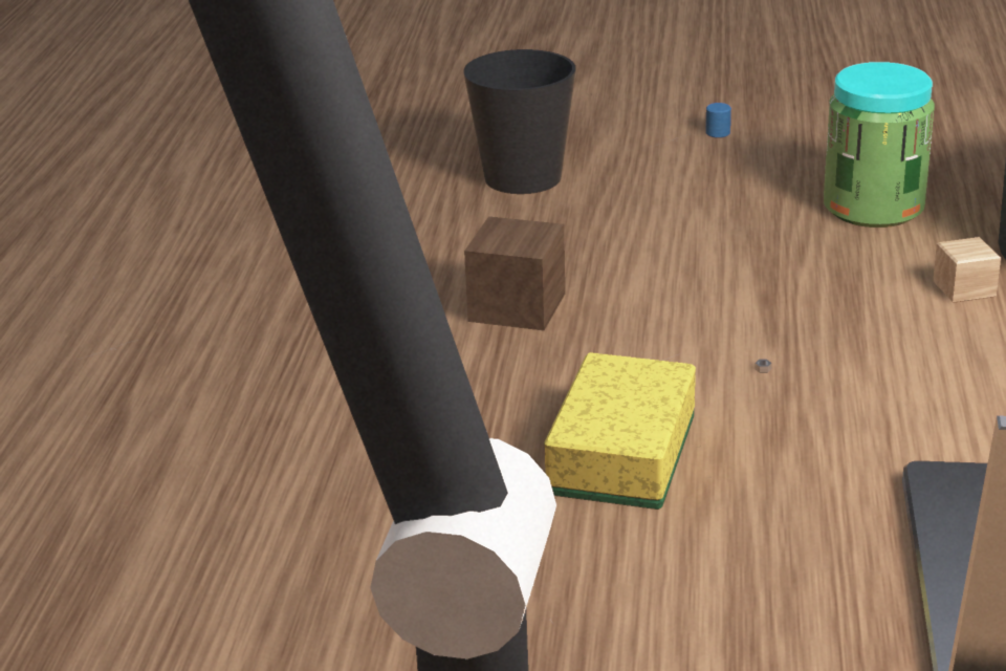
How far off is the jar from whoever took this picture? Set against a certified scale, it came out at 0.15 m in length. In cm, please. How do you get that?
True span = 15.0 cm (as stated)
Endpoints: (870, 227), (885, 62)
Span in the image = √((885 − 870)² + (227 − 62)²) = 166 px
Focal length ≈ 1720 px
Depth = focal length × true span ÷ span in the image = 1720 × 15.0 ÷ 166 = 155.4 cm
